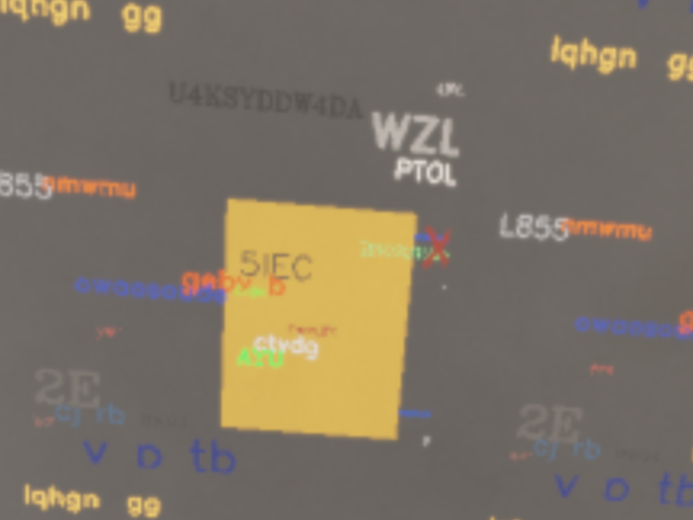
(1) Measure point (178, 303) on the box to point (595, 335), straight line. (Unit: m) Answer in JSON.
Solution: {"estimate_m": 0.057}
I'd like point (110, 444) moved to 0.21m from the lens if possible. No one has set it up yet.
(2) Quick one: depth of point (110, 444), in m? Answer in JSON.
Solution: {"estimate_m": 0.14}
